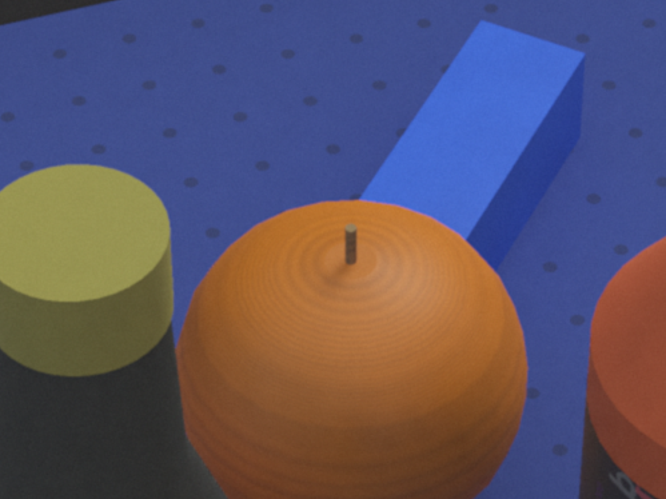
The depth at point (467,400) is 765 mm.
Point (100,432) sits 565 mm from the camera.
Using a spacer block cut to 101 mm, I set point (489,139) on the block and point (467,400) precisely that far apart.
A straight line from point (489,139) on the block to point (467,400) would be 101 mm long.
